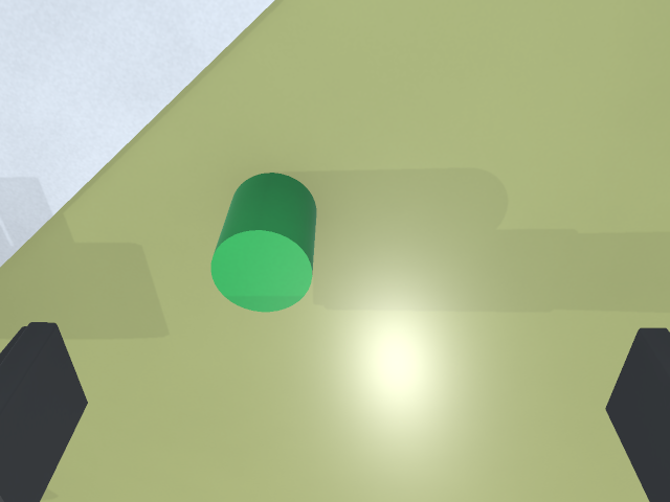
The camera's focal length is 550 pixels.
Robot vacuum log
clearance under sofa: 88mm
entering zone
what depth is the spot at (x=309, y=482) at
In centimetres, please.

Approximately 18.6 cm.

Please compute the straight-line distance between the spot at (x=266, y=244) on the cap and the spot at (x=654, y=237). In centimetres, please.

Approximately 9.3 cm.

